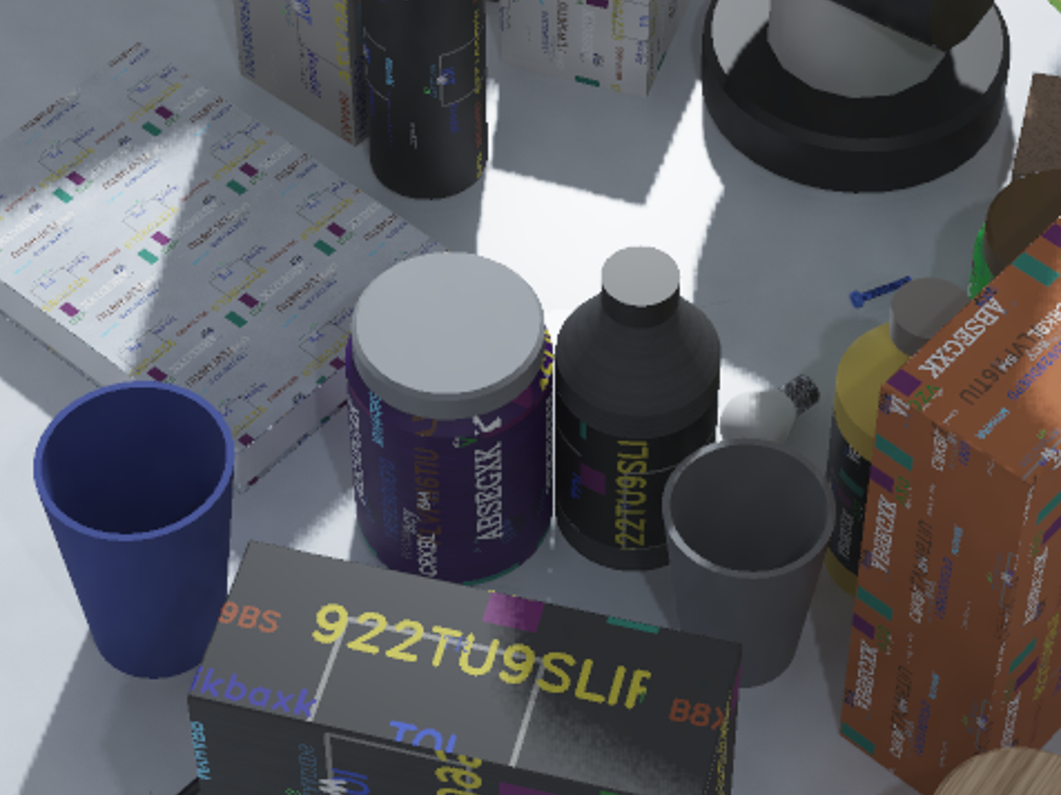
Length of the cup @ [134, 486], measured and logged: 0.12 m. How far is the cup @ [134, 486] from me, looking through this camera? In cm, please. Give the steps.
Real span = 12.0 cm (as stated)
Endpoints: (133, 381), (133, 675)
Span in pixels = 675 - 381 = 294 px
Focal length ~ 3170 px
Distance from the camera = focal length * real span / span in pixels = 3170 * 12.0 / 294 = 129.4 cm
